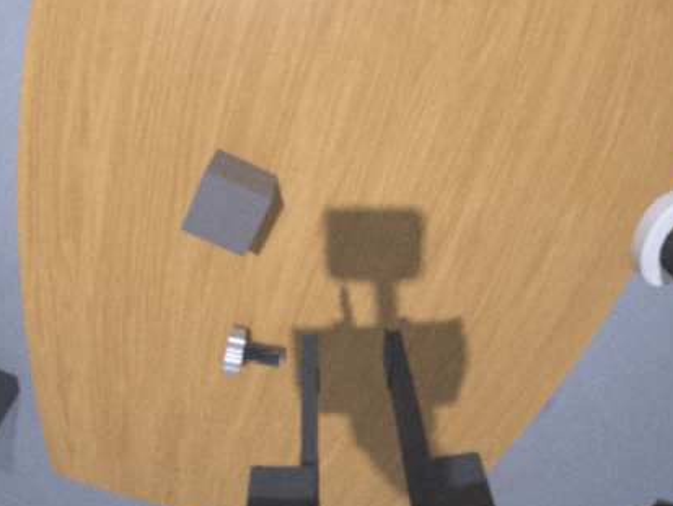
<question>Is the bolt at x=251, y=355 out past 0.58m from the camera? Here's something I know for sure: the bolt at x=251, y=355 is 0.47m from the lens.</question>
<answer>No</answer>
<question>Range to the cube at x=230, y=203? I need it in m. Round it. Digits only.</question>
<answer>0.36</answer>
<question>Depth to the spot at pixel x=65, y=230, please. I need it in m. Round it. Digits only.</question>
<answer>0.42</answer>
